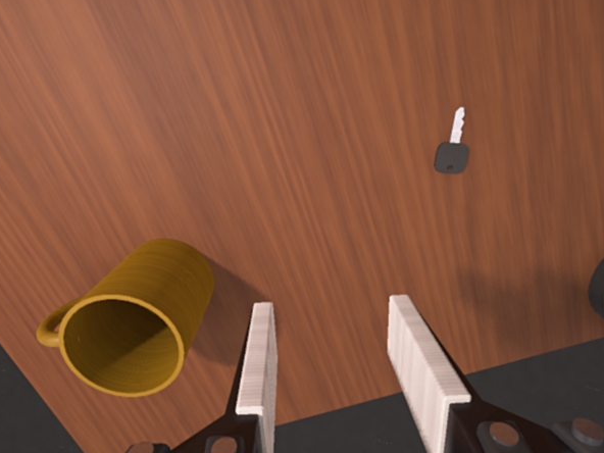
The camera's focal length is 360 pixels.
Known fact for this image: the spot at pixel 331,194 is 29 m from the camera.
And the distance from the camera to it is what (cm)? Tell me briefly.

Roughly 28.6 cm. The 29 m figure must have the wrong number or unit.

